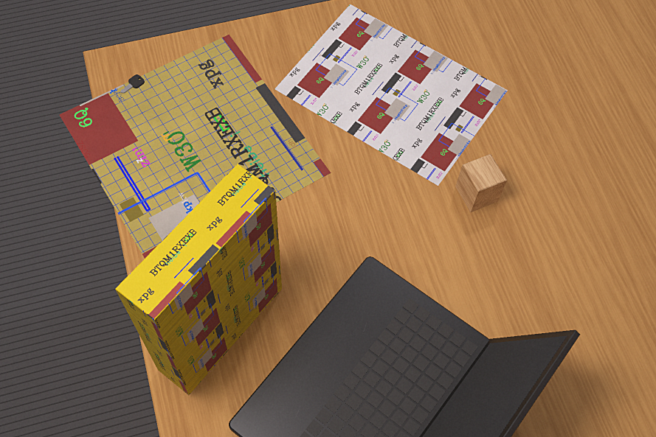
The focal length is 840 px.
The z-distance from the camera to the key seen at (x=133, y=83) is 130.5 cm.
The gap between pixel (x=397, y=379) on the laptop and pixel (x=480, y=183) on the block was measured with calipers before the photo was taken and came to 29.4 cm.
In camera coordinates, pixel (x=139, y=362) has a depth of 174.9 cm.
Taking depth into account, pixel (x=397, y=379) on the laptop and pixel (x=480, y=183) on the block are 29.4 cm apart.
